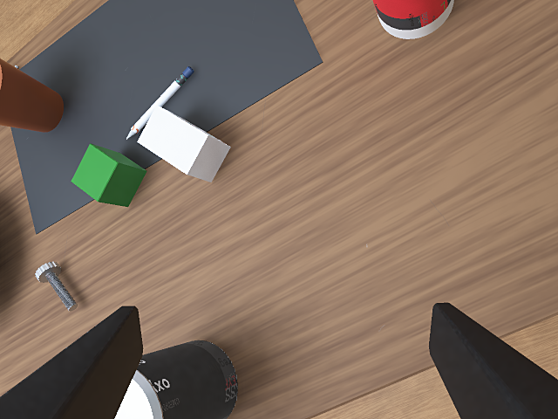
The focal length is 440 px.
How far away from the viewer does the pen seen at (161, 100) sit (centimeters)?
Its depth is about 43.3 cm.
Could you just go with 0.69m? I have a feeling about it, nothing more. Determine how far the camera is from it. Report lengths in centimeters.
About 43.3 cm.
